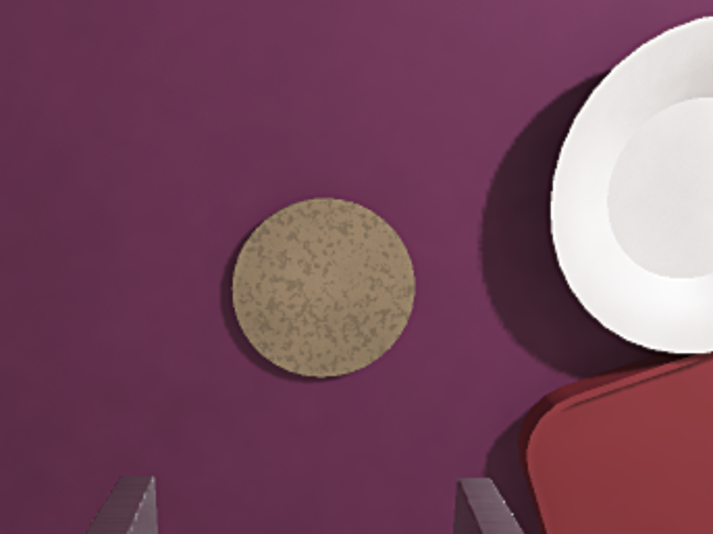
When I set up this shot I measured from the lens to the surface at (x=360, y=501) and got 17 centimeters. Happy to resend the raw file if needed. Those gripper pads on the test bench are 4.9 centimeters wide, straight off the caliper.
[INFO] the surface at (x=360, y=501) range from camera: 17 centimeters.
